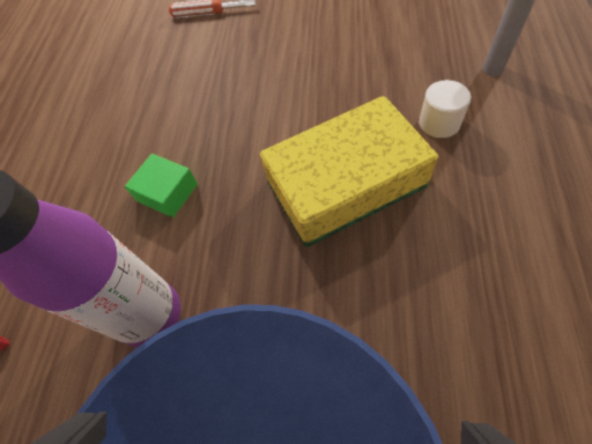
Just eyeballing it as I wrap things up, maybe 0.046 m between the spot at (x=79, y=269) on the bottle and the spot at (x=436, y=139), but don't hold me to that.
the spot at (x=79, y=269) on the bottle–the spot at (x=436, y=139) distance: 0.263 m
